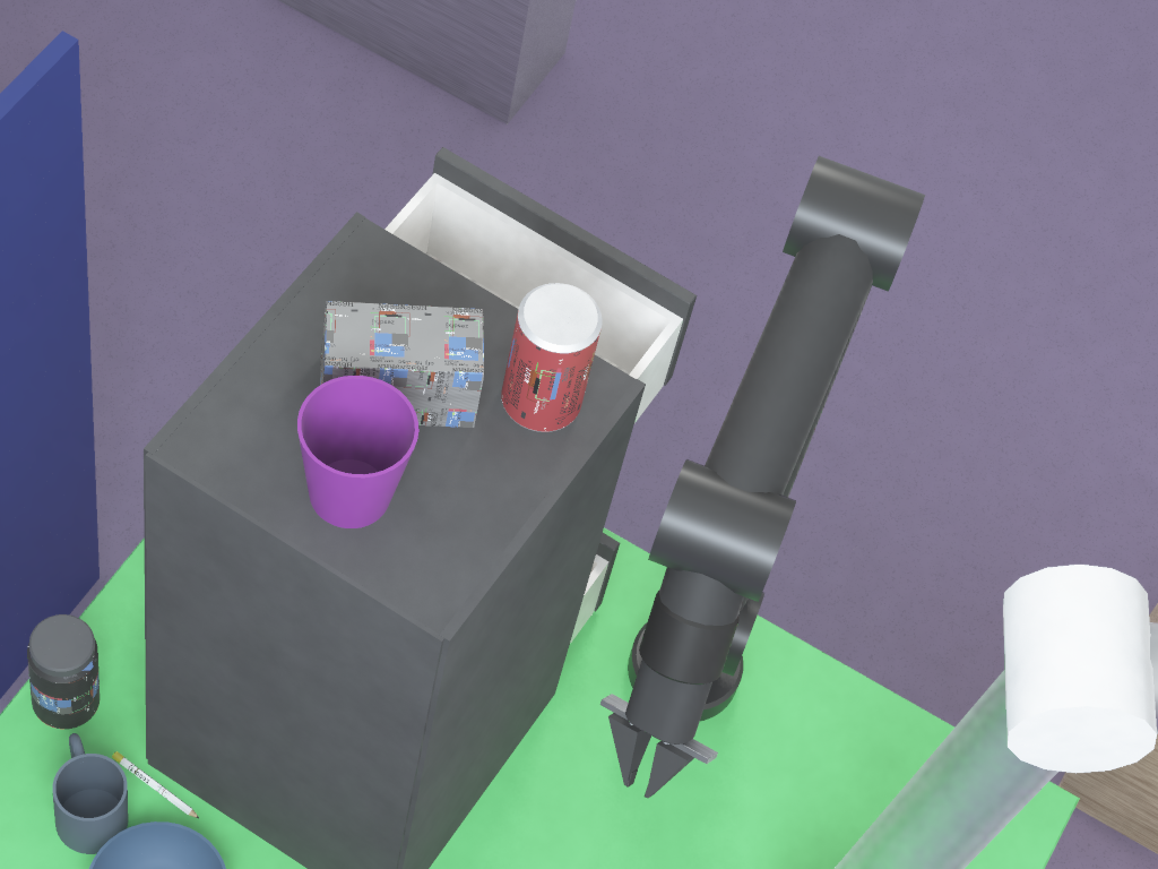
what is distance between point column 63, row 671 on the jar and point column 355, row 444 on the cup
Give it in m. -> 0.53 metres.
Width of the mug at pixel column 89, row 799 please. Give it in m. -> 0.07 metres.
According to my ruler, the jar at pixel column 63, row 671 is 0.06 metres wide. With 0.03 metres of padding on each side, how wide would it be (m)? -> 0.12 metres.
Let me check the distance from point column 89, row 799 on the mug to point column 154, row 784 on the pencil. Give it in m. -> 0.06 metres.
